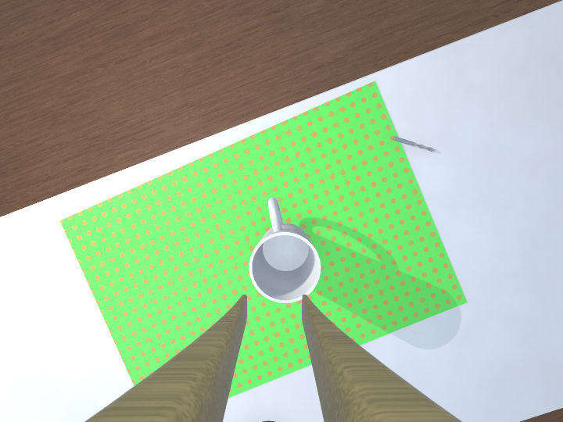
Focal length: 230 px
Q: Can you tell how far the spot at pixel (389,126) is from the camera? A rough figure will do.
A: 32 cm
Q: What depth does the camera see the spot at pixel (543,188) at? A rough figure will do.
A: 32 cm
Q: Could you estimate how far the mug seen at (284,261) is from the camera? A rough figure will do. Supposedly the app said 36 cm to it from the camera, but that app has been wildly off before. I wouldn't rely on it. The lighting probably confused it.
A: 33 cm
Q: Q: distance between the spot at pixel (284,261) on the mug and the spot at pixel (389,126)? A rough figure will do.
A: 24 cm
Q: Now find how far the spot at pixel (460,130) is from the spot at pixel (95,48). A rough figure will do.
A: 141 cm
